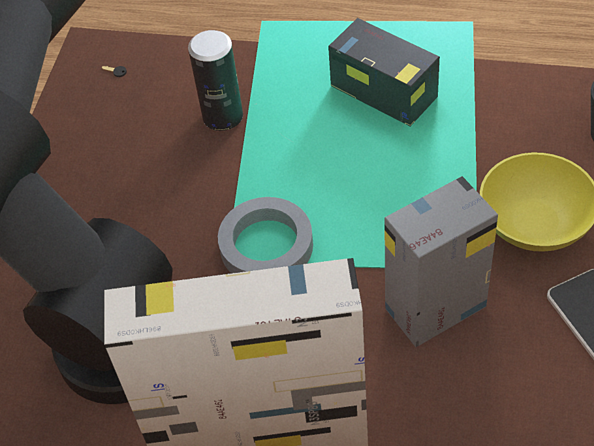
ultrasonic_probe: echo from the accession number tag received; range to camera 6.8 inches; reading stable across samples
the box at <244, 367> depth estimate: 36.8 inches.
